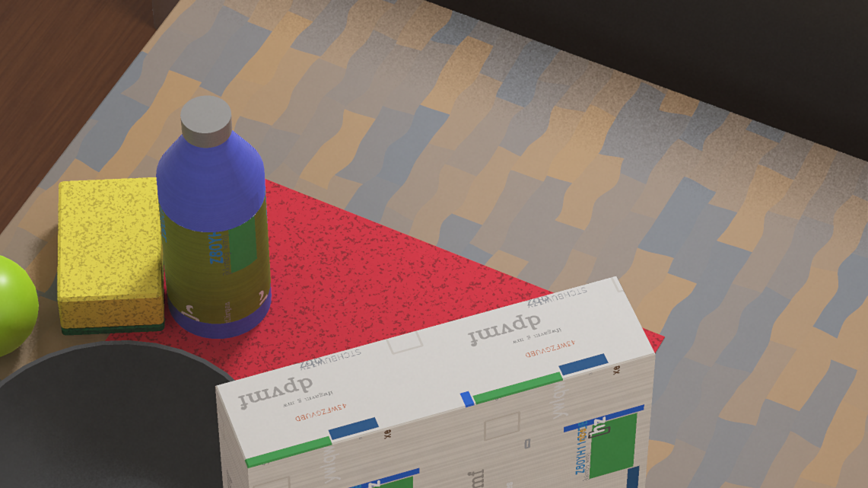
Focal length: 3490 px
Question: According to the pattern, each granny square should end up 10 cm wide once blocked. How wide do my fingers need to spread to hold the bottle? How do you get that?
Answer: Distance ~ 210.7 cm
Edges: (159, 220), (266, 213)
Size in pixels = sqrt((266 - 159)**2 + (220 - 213)**2) = 107 px
True size = distance * size in pixels / focal length = 210.7 * 107 / 3490 = 6.5 cm
